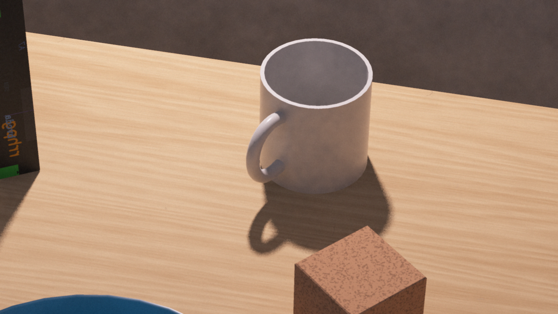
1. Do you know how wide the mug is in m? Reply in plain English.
The mug: about 0.08 m.
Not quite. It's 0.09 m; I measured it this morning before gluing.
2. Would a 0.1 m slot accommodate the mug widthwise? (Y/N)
Y
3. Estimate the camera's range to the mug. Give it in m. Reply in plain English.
1.38 m.
